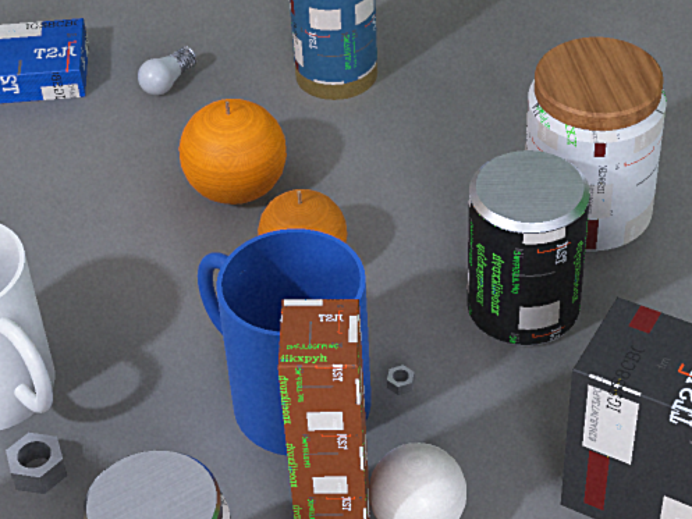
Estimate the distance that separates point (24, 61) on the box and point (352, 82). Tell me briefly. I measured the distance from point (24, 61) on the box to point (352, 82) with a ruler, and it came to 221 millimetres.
221 millimetres, as you mentioned.

